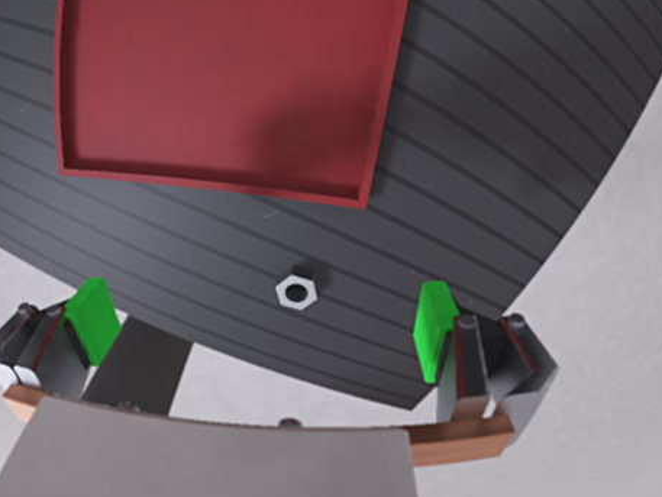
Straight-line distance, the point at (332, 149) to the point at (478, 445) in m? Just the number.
0.131
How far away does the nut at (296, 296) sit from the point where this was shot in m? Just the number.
0.197
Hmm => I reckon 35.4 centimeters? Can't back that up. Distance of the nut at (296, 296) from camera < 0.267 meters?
yes
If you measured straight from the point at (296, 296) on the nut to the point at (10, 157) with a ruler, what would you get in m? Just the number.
0.19
